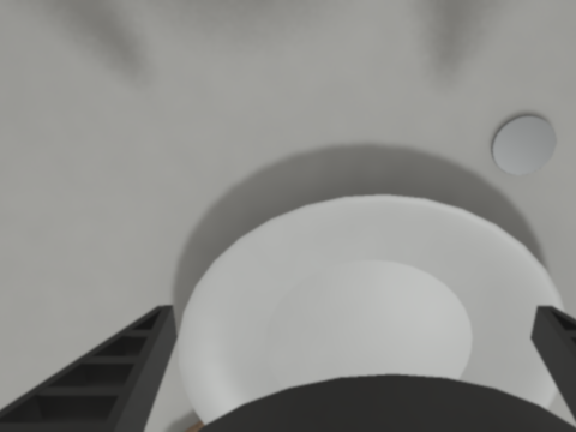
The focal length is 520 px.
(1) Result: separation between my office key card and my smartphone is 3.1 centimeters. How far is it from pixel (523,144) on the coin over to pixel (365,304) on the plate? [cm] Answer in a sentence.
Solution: Taking depth into account, pixel (523,144) on the coin and pixel (365,304) on the plate are 9.3 centimeters apart.
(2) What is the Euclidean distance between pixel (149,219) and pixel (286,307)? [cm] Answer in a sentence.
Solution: Taking depth into account, pixel (149,219) and pixel (286,307) are 7.1 centimeters apart.
